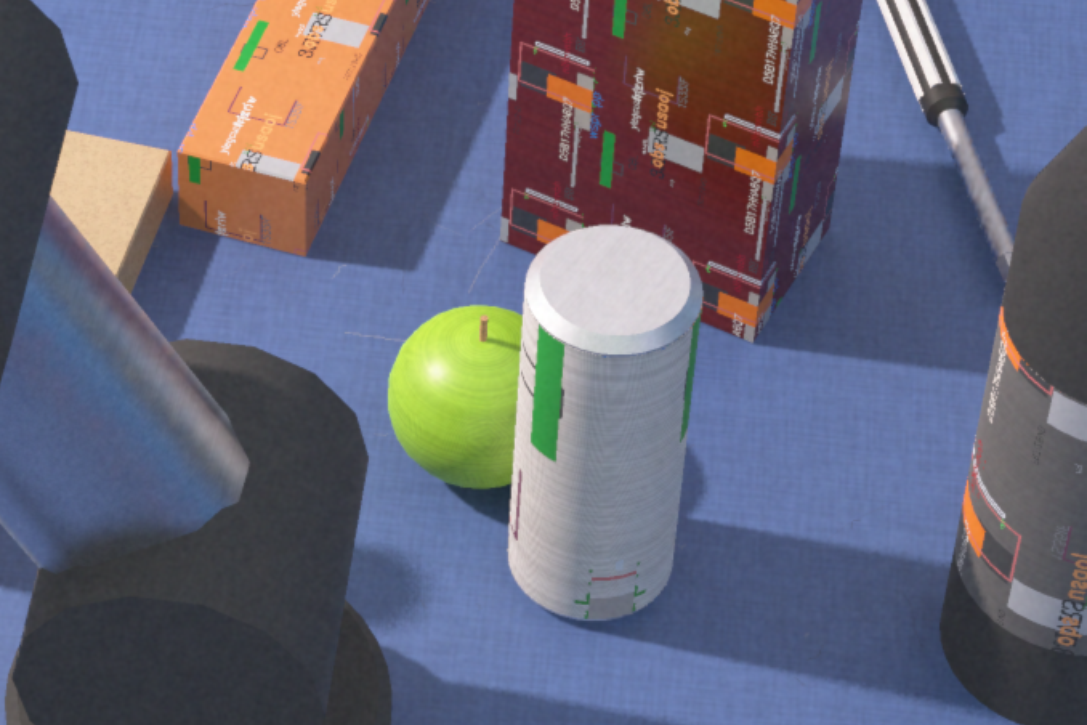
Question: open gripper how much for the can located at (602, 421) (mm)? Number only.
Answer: 52

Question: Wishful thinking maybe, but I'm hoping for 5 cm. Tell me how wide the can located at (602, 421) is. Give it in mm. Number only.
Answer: 52

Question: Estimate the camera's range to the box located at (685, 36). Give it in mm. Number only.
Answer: 1251

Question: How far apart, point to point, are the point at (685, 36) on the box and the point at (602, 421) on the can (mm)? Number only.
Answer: 146

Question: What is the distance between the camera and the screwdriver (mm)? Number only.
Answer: 1393

